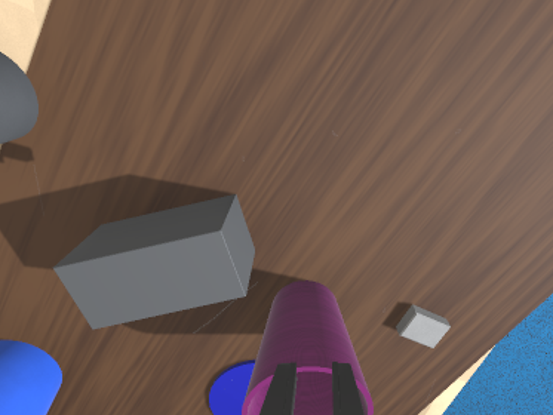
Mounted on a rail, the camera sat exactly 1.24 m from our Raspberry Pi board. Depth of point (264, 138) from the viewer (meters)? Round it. 0.24
